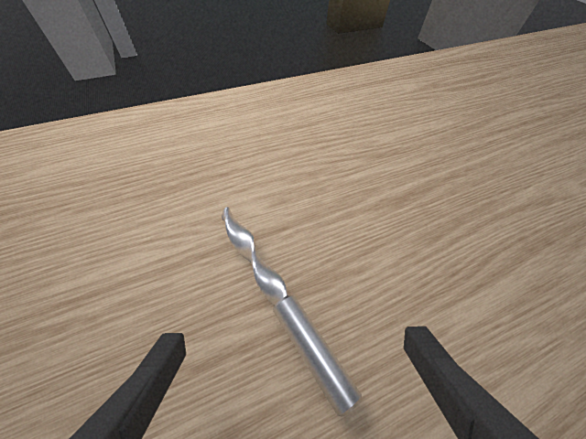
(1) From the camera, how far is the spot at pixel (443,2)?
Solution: About 190.8 cm
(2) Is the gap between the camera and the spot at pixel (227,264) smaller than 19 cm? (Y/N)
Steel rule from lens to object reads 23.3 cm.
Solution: N
